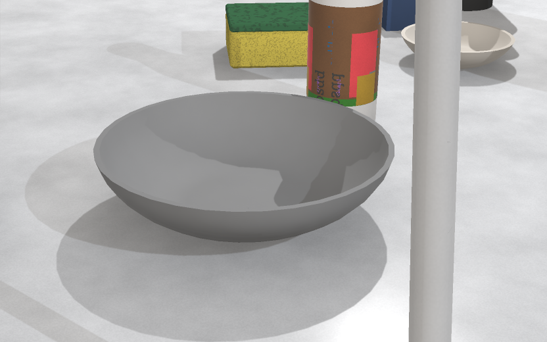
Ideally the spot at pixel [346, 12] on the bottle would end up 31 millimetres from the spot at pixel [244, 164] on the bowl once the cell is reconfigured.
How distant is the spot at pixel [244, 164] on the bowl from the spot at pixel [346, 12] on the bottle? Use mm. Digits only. 113
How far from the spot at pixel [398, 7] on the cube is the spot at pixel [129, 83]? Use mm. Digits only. 257
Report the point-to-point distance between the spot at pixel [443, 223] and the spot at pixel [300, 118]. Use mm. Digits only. 272
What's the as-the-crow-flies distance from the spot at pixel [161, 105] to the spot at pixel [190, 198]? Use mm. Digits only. 65
